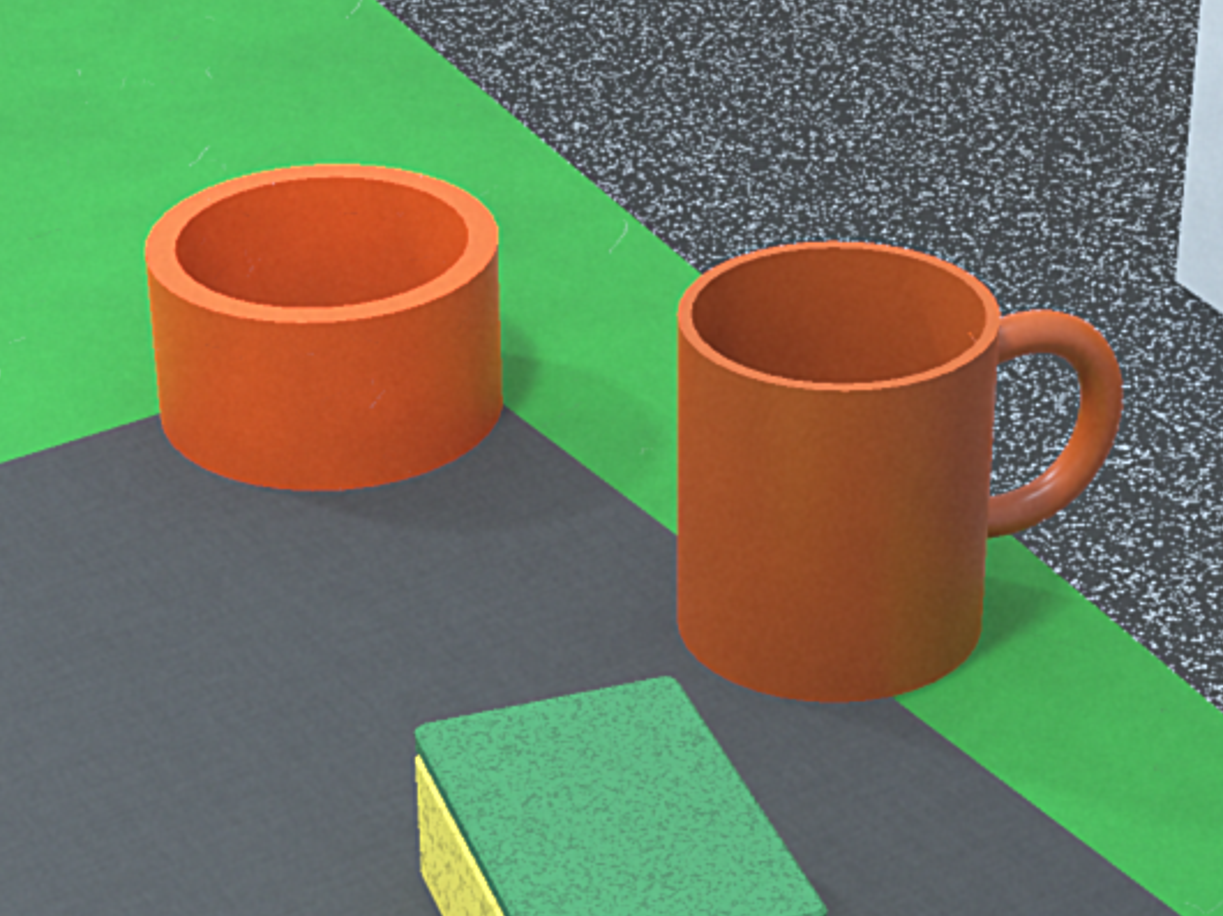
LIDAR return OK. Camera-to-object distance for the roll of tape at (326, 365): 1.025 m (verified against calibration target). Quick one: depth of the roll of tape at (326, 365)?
1.025 m

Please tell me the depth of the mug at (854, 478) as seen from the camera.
0.909 m

